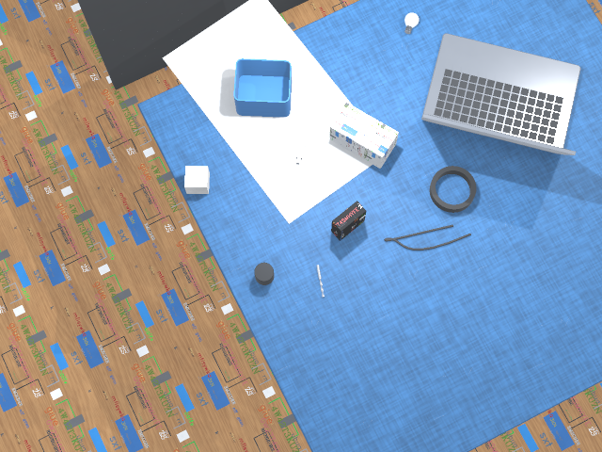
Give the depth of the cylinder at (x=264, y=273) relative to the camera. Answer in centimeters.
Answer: 230 centimeters
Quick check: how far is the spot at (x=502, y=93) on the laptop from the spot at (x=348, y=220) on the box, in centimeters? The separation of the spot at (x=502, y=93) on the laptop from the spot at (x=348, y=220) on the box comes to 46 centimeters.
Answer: 46 centimeters
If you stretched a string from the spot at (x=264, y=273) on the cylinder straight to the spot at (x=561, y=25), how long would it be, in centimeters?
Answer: 86 centimeters
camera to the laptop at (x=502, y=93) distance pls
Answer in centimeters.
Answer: 241 centimeters
